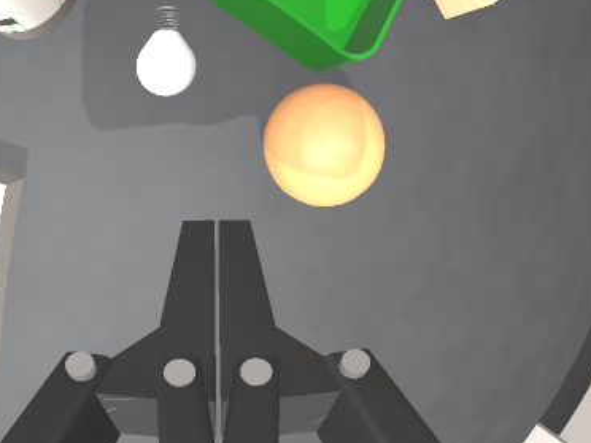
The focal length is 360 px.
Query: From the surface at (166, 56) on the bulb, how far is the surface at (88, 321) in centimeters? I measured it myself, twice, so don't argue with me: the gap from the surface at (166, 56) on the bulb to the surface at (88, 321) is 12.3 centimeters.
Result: 12.3 centimeters
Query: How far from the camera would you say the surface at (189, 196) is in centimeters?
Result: approximately 14.9 centimeters
